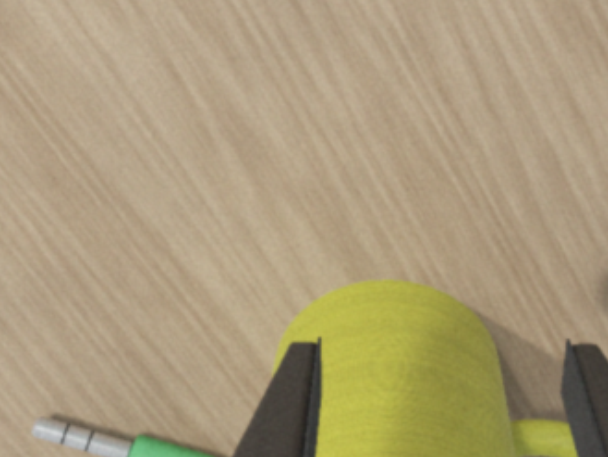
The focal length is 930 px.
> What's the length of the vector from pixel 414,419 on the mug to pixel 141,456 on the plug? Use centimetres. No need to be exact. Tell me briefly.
Estimated: 11 centimetres.
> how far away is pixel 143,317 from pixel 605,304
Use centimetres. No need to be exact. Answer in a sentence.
That's roughly 13 centimetres.
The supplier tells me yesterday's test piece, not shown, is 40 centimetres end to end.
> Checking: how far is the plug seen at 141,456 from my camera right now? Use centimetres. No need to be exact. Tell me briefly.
About 29 centimetres from the camera.
